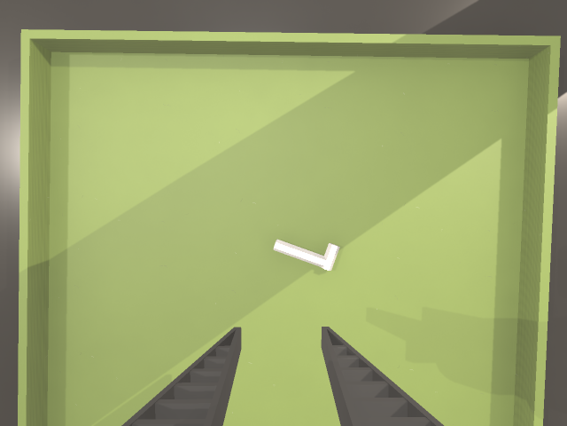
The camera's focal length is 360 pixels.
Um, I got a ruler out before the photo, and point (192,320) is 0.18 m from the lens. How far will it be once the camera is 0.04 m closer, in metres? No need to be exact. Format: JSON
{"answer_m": 0.14}
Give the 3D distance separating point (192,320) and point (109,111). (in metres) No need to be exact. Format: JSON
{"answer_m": 0.11}
